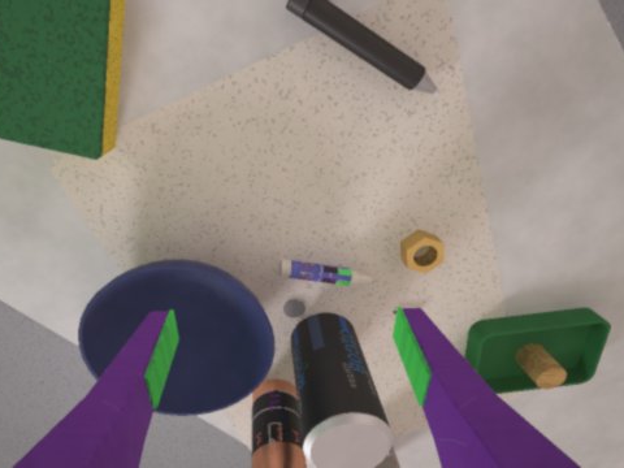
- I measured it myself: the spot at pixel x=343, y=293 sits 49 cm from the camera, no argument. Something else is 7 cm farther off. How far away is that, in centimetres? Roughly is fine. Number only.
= 56
